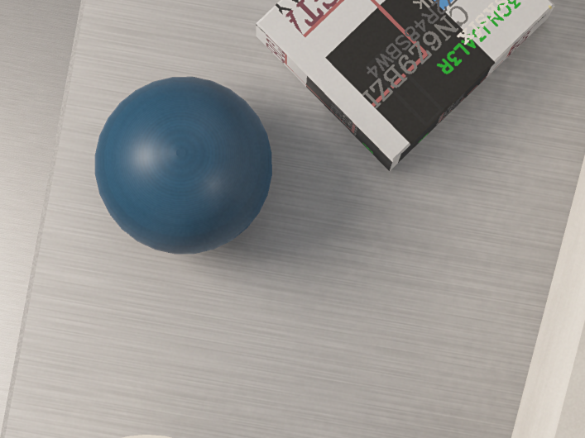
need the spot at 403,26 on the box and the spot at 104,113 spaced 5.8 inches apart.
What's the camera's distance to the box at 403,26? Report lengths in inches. 40
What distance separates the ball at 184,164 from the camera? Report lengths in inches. 38.2
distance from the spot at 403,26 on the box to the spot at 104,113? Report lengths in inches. 4.8
